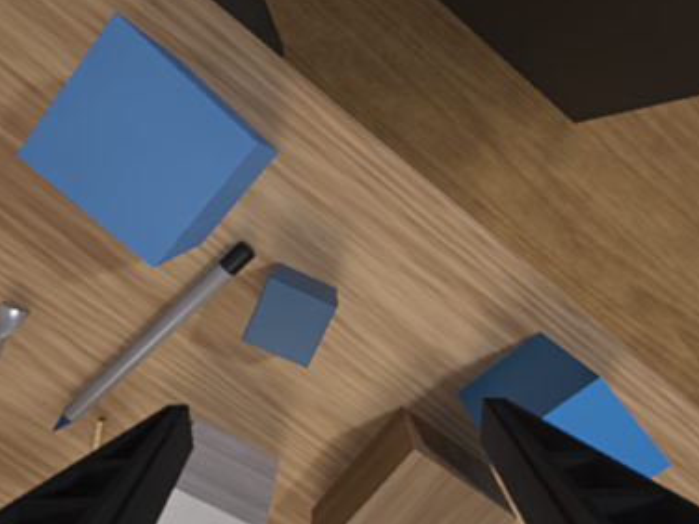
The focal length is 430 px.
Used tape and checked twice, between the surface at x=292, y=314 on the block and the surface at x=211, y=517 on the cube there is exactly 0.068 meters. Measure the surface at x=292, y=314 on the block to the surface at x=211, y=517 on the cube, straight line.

0.068 meters

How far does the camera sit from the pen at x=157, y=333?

0.146 meters

